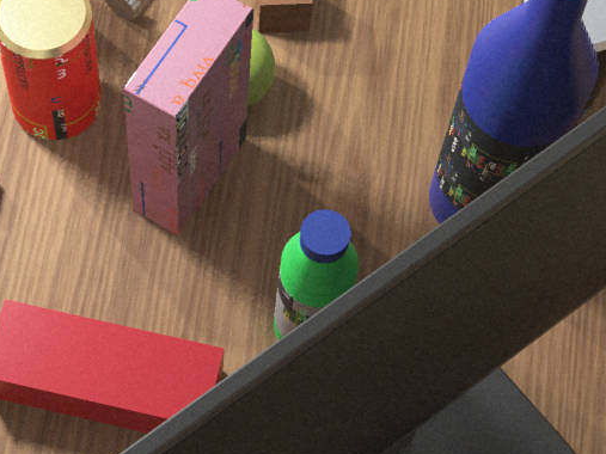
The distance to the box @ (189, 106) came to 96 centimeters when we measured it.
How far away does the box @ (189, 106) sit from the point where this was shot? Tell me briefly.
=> The depth is 96 centimeters.
